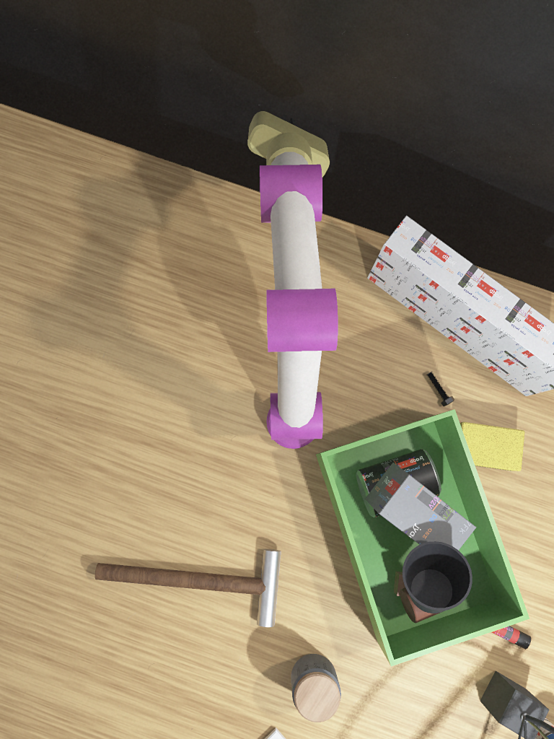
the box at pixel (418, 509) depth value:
958 mm
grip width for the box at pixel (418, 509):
66 mm
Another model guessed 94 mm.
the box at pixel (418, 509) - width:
66 mm
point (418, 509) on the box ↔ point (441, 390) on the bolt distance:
225 mm
